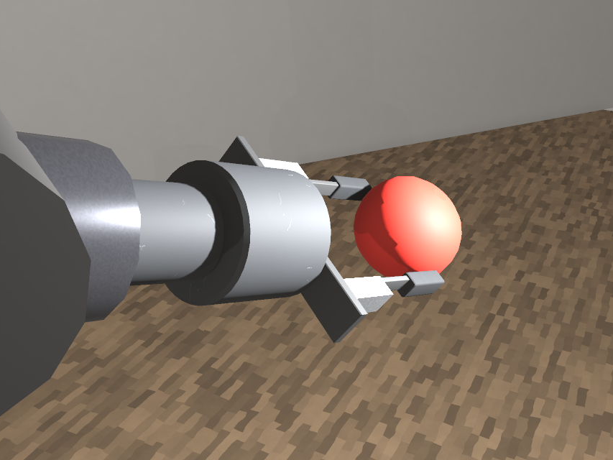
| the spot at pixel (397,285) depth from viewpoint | 429 millimetres |
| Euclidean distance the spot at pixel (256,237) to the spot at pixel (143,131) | 2559 millimetres |
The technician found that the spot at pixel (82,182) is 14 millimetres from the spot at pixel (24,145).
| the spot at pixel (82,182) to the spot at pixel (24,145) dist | 14 millimetres |
